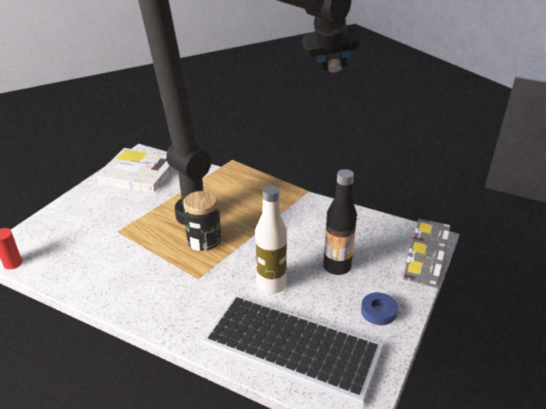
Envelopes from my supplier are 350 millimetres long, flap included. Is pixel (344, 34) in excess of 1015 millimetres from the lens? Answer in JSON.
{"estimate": true}
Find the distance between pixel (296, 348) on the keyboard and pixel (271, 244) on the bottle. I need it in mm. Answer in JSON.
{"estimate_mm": 191}
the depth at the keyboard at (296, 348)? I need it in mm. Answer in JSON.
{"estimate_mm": 927}
